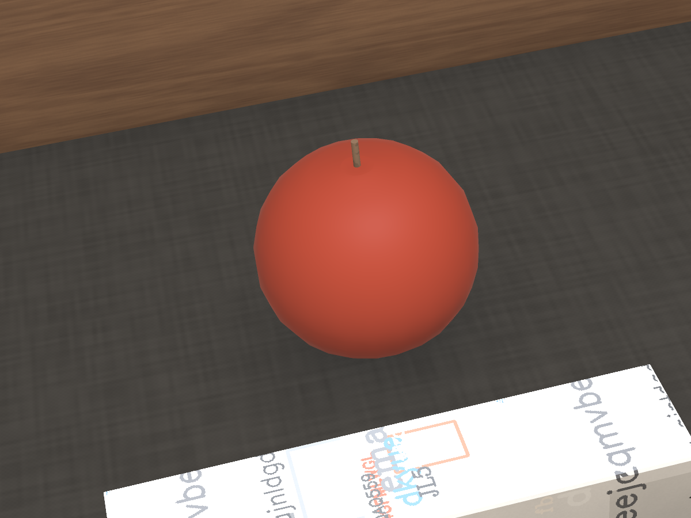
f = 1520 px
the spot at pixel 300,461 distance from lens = 0.47 meters.
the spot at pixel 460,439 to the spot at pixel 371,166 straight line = 0.11 meters.
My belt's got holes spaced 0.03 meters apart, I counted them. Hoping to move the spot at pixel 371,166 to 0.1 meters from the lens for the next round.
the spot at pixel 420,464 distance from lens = 0.46 meters.
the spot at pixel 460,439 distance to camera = 0.47 meters.
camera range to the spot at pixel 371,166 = 0.52 meters.
